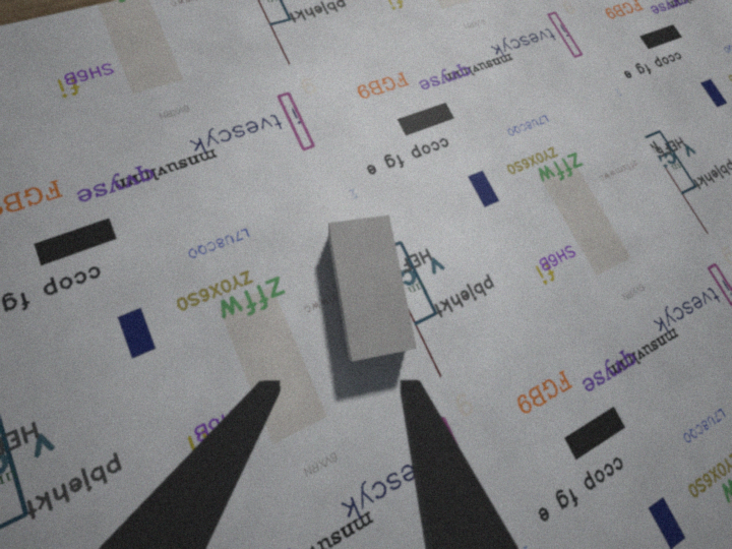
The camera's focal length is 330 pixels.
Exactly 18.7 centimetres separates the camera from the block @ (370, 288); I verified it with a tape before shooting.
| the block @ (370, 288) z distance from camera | 18.7 centimetres |
